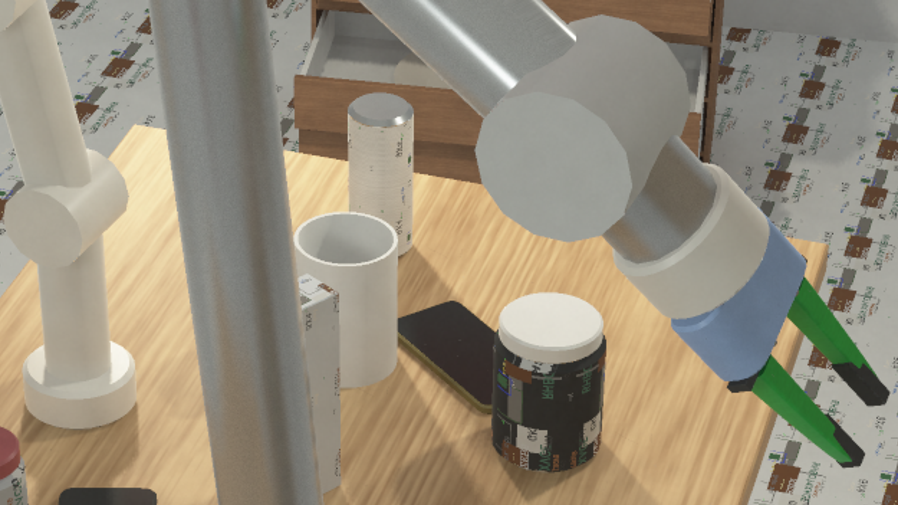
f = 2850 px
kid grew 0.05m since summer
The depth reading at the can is 2.32m.
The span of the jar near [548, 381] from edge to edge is 0.08m.
